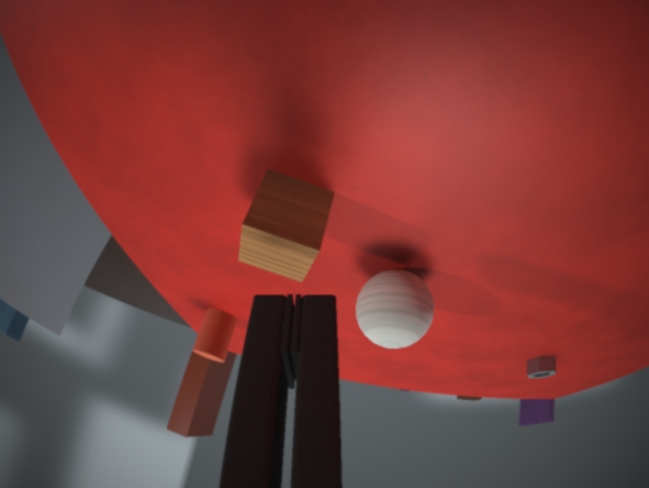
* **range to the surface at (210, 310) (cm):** 30.7
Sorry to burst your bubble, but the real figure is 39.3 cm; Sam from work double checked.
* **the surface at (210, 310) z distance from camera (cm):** 39.3
